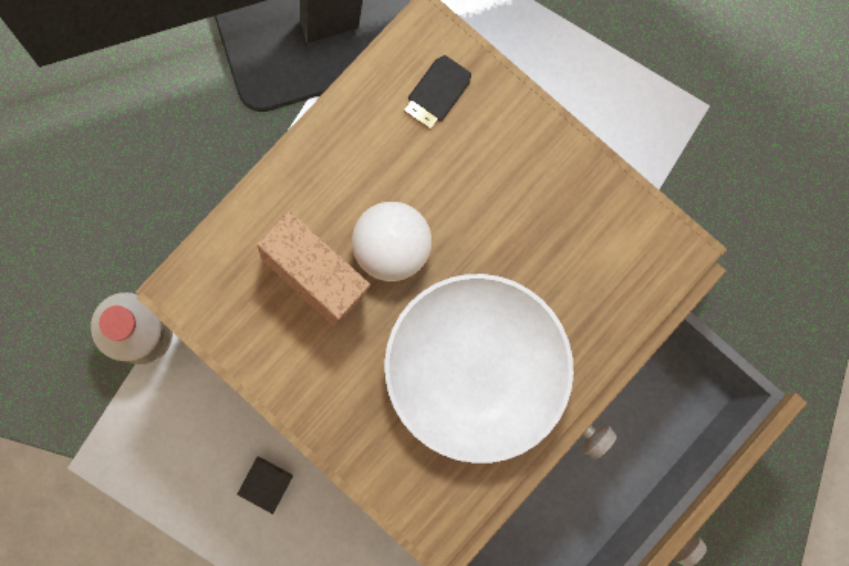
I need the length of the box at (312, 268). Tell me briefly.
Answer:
Somewhere around 7.1 cm.
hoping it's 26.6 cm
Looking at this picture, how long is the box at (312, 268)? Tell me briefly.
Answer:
Looks like 7.1 cm.
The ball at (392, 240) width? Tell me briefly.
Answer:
5.1 cm or so.
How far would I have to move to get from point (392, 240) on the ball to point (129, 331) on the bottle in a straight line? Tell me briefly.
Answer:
Just about 30.5 cm.
